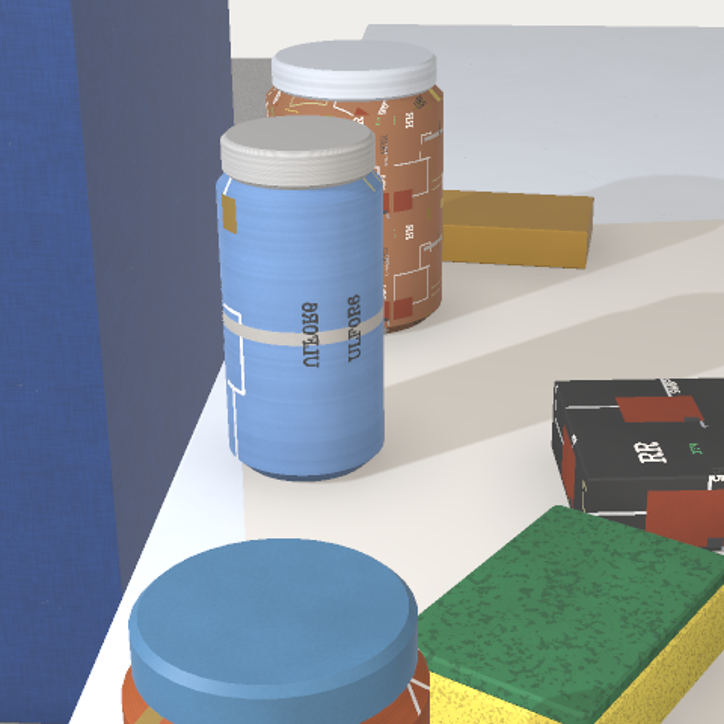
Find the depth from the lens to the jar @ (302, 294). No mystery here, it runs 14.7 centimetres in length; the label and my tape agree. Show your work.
True size: about 14.7 cm, as given
Opposite edges: (298, 115), (301, 481)
Apparent size = sqrt((301 - 298)^2 + (481 - 115)^2) = 366 px
Focal length: about 1490 px
Depth = focal length * true size / apparent size = 1490 * 14.7 / 366 = 59.8 cm
